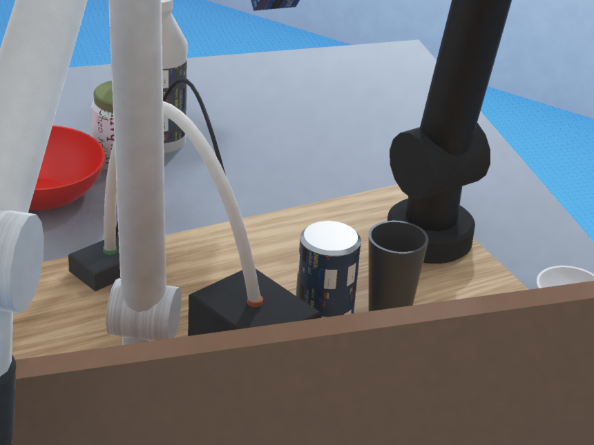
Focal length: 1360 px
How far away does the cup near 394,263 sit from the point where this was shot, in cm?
147.6 cm
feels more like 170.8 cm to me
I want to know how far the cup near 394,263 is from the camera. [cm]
147.6 cm
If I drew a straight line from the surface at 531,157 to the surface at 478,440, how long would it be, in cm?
271.1 cm
